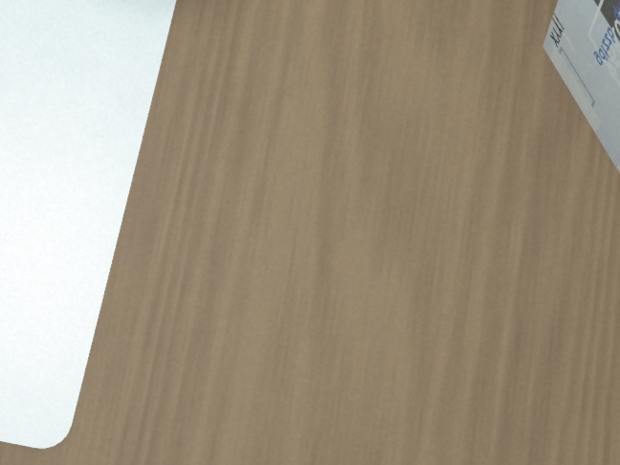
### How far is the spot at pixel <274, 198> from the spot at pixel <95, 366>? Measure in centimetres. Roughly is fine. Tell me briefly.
roughly 12 cm

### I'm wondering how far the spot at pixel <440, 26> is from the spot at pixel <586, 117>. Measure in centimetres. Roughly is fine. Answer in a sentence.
I'd say 8 cm.

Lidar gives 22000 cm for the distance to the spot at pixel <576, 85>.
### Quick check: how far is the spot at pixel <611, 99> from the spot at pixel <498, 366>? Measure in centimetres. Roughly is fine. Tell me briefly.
Estimated: 13 cm.

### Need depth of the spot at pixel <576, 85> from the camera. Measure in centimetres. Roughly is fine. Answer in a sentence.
That 22000 cm doesn't fit this picture. I'd estimate 78 cm.

